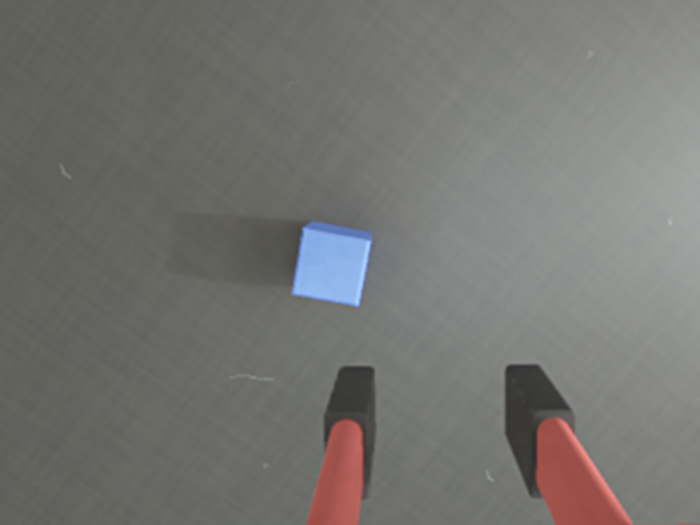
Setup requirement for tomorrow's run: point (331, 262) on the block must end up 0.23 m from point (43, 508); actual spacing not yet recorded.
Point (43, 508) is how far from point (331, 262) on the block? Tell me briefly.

About 0.25 m apart.

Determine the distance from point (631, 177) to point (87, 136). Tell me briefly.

Just about 0.31 m.

